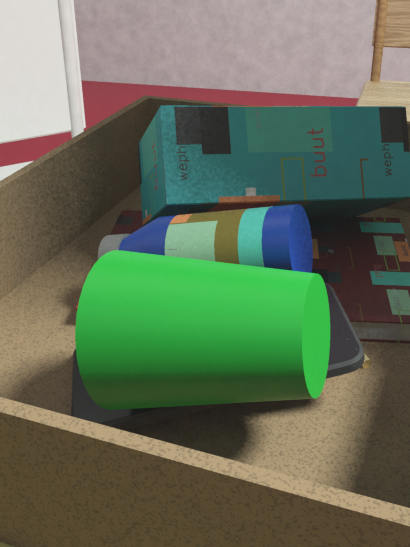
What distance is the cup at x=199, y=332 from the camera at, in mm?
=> 290
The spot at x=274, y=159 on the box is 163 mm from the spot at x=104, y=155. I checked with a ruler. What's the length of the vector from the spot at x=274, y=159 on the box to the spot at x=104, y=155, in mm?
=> 163
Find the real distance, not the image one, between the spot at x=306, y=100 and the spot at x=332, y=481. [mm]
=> 3367
